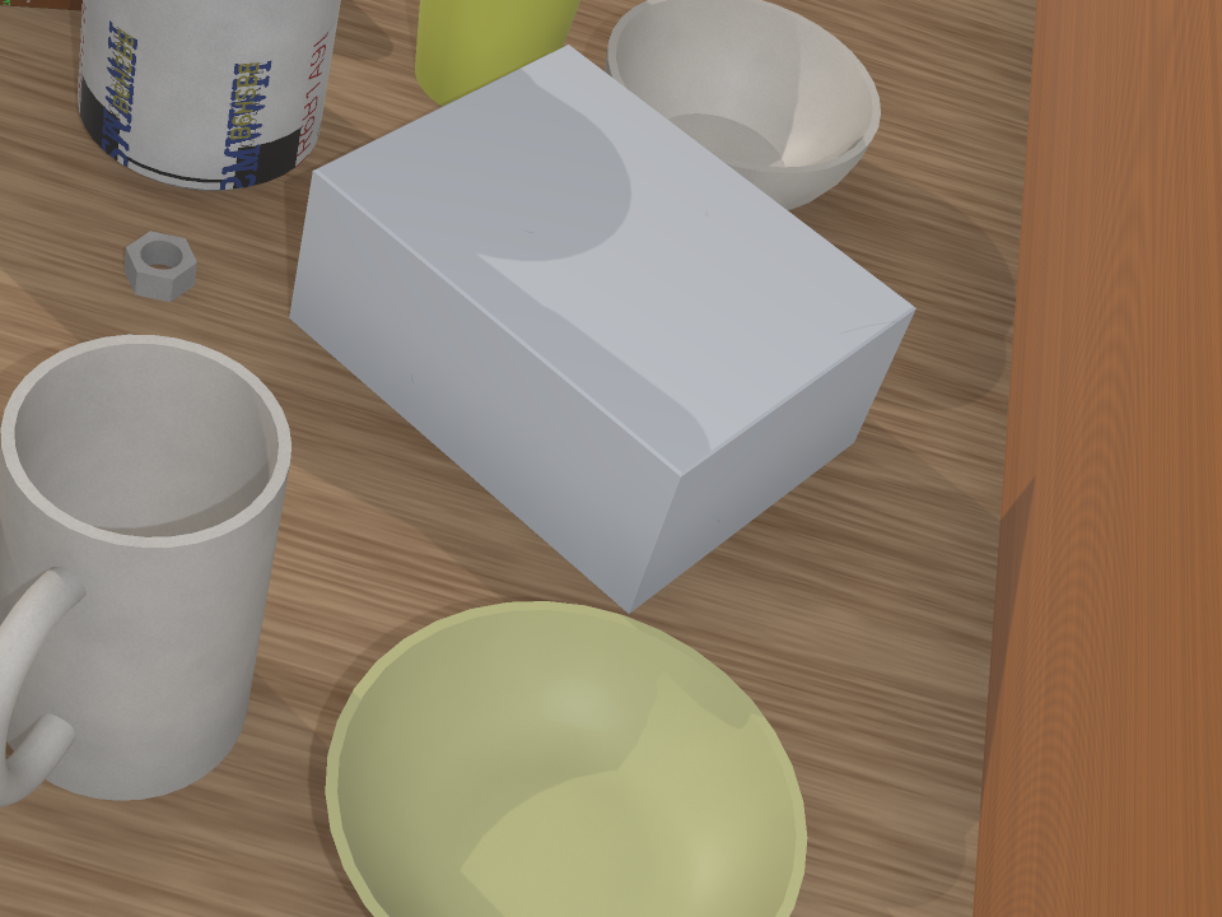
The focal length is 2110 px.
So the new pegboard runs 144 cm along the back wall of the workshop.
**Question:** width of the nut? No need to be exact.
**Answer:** about 2 cm

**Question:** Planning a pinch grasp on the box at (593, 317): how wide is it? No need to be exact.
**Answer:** about 16 cm

